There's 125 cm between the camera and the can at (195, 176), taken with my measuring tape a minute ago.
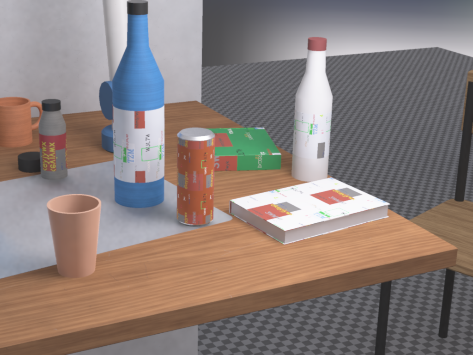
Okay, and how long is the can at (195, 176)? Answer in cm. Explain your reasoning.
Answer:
Depth = 125.0 cm (your figure)
Endpoints: (195, 127), (195, 226)
Span in pixels = 226 - 127 = 99 px
Focal length ~ 880 px
Physical span = depth * span in pixels / focal length = 125.0 * 99 / 880 = 14.1 cm
